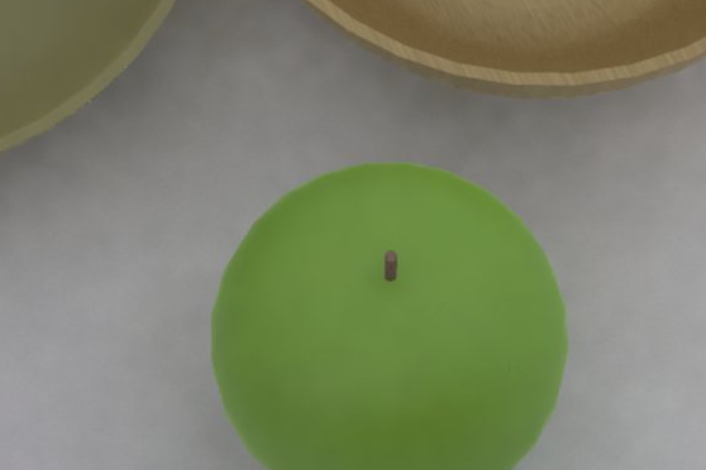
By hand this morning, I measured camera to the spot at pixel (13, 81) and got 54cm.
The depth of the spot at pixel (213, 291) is 53cm.
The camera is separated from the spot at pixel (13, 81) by 54cm.
